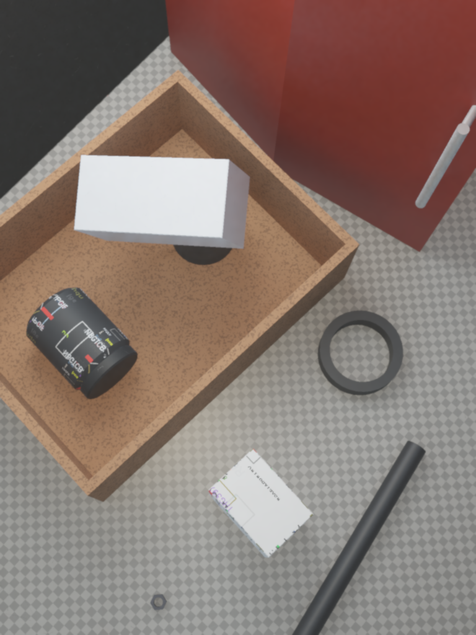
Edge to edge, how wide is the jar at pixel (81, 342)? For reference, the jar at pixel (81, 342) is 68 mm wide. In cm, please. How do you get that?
Actual span = 6.8 cm (your figure)
No estimate is needed, so the answer is 6.8 cm.
